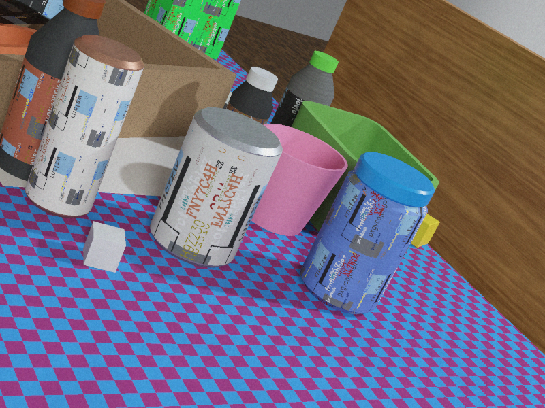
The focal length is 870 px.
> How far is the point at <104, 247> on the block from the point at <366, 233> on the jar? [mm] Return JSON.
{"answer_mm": 205}
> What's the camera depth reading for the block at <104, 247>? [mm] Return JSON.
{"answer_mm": 618}
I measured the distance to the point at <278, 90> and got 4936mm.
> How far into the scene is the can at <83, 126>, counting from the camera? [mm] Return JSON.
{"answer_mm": 633}
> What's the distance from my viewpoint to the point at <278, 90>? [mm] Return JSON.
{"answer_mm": 4936}
